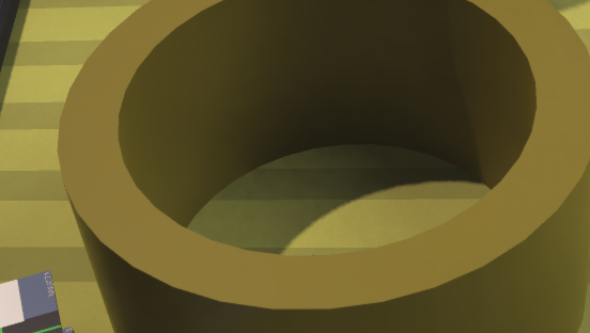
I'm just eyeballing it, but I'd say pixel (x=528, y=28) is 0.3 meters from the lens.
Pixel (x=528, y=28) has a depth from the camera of 0.239 meters.
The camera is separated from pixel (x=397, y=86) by 0.276 meters.
